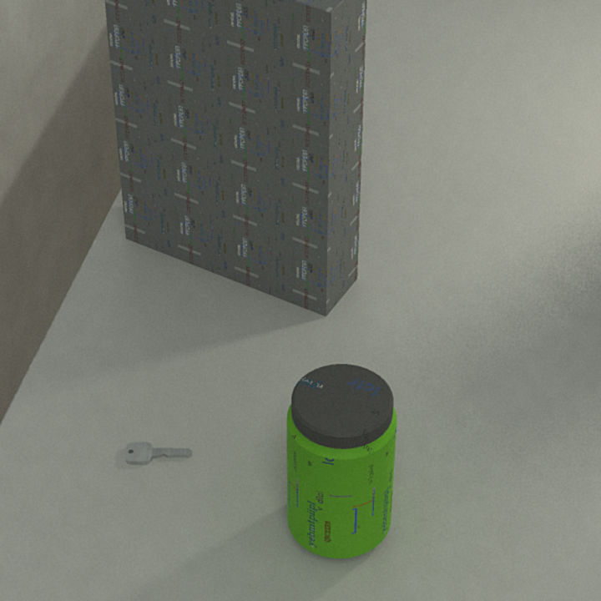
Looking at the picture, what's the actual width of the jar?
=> 72 millimeters
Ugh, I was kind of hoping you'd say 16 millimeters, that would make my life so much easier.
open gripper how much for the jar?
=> 72 millimeters
